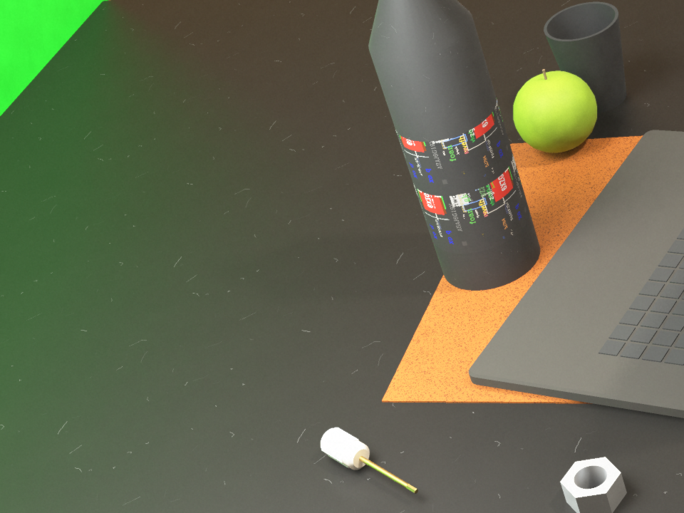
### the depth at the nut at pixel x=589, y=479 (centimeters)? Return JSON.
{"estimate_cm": 134}

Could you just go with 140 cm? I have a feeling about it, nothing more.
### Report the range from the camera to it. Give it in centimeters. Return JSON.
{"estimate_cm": 134}

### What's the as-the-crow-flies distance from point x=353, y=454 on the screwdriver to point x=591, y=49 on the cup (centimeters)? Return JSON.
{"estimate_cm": 51}

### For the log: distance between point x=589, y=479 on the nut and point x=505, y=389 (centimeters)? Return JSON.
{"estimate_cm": 14}

